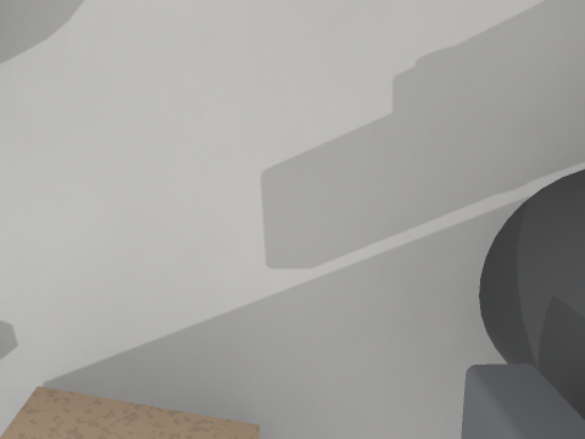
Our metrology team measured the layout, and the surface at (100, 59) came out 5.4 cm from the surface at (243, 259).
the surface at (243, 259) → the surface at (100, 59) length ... 5.4 cm
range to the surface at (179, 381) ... 13.7 cm
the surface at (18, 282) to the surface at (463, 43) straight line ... 11.4 cm
